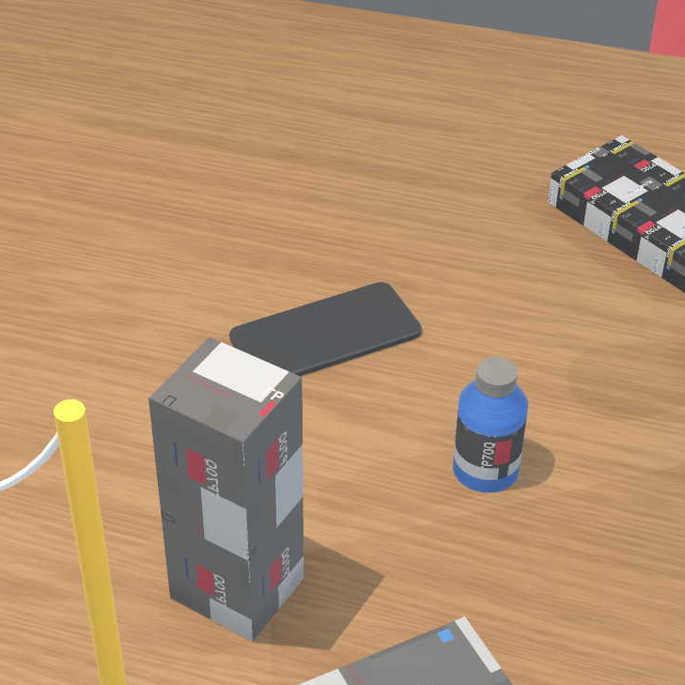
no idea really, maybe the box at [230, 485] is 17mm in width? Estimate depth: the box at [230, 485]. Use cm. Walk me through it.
Actual size ≈ 9.9 cm
Edge pixels: (159, 490), (302, 488)
Size in pixels = √((302 - 159)² + (490 - 488)²) = 143 px
Focal length ≈ 1510 px
Depth = focal length × actual size / size in pixels = 1510 × 9.9 / 143 = 104.5 cm
